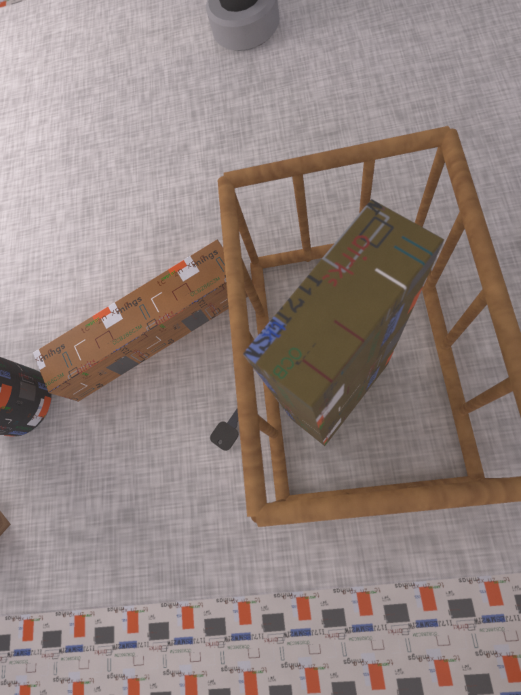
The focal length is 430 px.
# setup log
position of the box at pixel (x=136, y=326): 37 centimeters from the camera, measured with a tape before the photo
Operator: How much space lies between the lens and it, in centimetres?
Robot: 37
